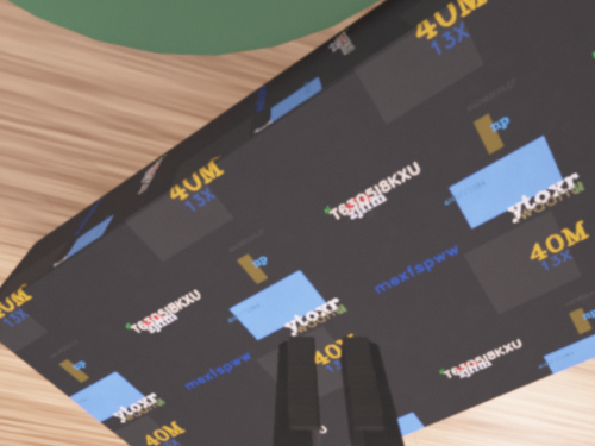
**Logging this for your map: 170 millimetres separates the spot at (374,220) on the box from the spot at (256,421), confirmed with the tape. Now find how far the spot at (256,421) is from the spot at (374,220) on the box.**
170 millimetres

